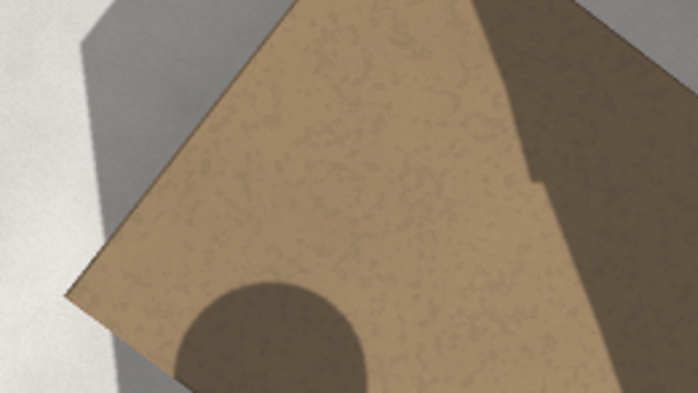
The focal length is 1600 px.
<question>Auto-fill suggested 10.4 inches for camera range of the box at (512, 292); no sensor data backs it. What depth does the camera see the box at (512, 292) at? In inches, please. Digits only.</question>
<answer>11.2</answer>
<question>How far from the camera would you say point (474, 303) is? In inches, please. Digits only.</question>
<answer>11.1</answer>
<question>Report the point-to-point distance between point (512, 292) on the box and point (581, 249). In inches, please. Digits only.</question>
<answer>0.6</answer>
